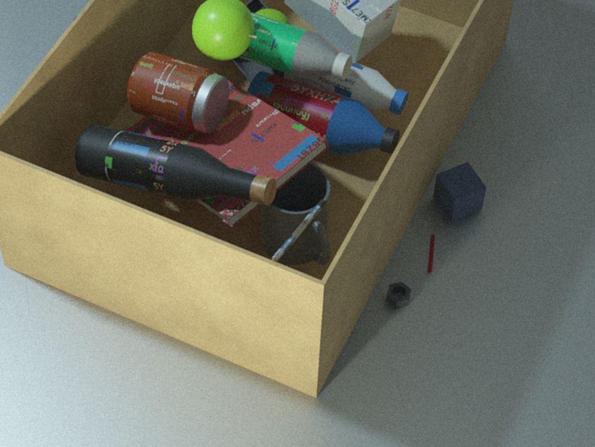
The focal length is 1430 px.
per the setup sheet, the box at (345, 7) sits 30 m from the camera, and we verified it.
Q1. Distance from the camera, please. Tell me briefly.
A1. About 1.7 m, going by the photo. Is 30 m a typo?

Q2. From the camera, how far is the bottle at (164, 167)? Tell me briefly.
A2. About 1.6 m.

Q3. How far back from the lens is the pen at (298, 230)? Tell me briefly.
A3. Approximately 1.6 m.

